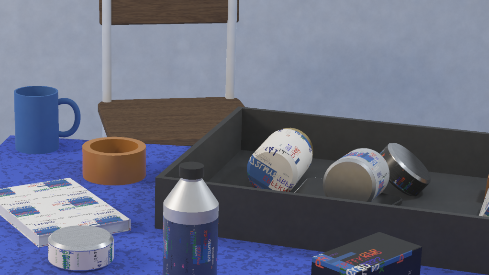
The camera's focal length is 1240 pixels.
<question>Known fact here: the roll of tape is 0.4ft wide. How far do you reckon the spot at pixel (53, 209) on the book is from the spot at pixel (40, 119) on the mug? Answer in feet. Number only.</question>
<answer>1.3</answer>
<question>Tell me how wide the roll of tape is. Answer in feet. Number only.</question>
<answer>0.4</answer>
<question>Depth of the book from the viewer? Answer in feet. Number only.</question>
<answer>7.2</answer>
